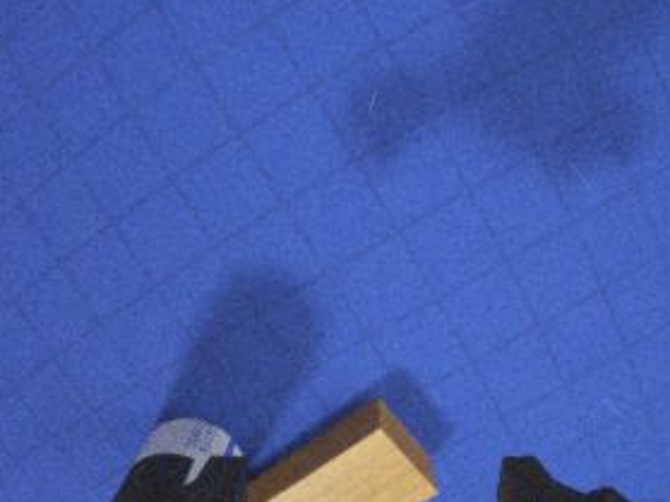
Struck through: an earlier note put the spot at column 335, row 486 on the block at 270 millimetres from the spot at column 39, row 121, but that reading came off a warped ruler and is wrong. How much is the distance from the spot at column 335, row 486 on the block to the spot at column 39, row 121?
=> 219 millimetres
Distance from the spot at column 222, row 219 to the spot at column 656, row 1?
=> 225 millimetres
